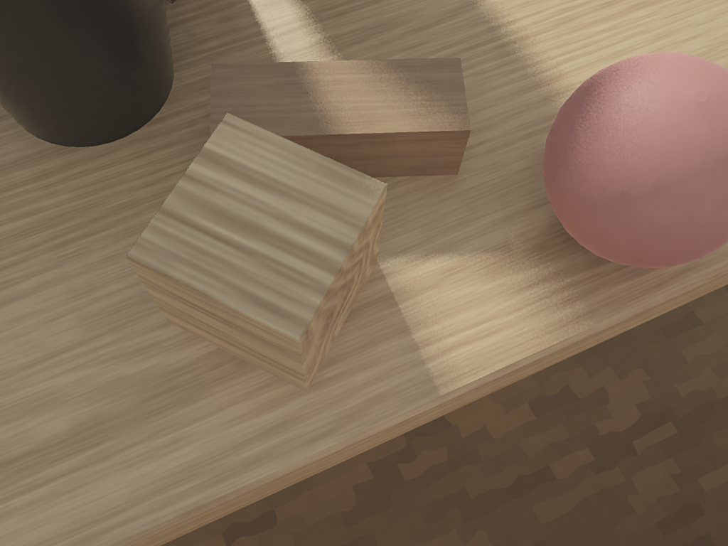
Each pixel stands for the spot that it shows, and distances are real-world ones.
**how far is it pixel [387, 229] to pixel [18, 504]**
14 centimetres

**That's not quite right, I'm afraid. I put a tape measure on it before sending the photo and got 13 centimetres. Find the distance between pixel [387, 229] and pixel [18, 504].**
13 centimetres

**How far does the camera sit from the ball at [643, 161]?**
18 centimetres

